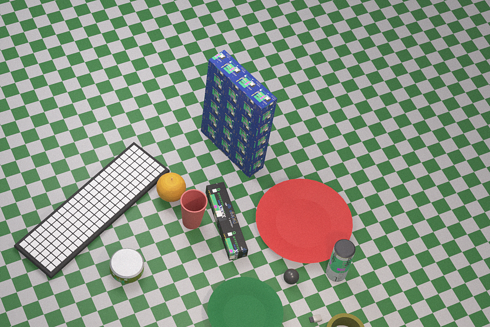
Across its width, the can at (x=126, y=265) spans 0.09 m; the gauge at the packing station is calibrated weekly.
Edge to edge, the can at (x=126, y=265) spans 0.09 m.
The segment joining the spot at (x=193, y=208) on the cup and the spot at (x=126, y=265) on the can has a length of 0.26 m.
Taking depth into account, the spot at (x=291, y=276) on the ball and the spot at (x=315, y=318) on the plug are 0.13 m apart.
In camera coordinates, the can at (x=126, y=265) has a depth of 2.96 m.
